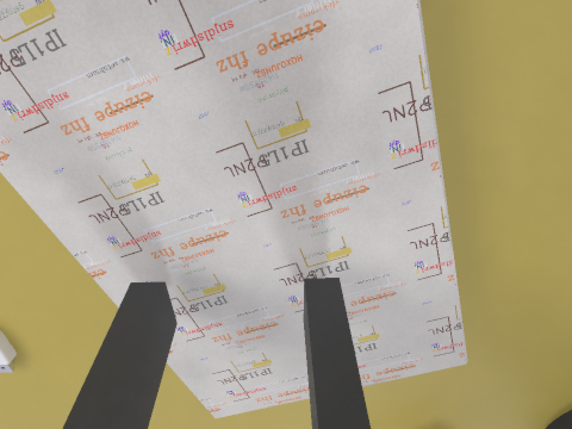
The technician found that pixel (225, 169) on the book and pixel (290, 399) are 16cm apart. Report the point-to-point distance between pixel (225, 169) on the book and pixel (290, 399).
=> 16cm
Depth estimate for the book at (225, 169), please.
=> around 13.6cm
